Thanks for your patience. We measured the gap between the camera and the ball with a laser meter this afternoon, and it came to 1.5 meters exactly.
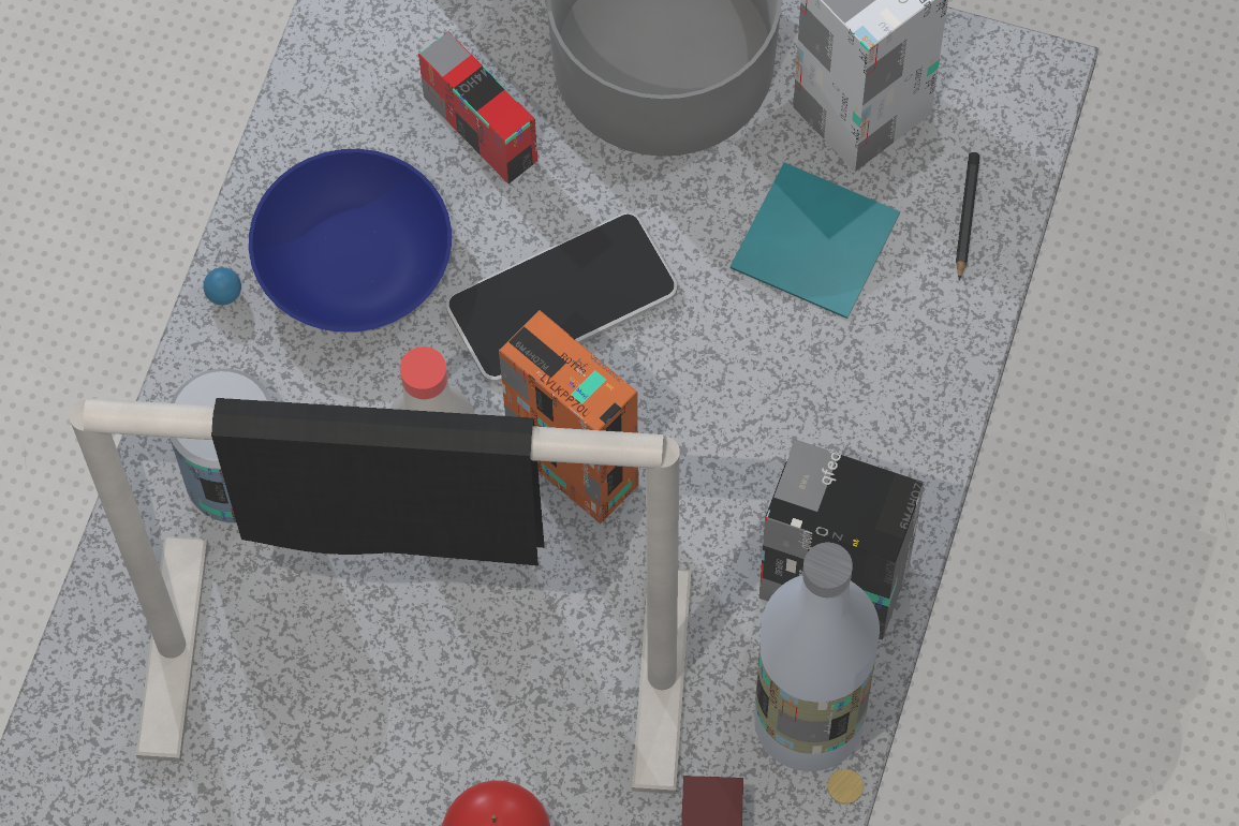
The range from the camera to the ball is 1.5 meters.
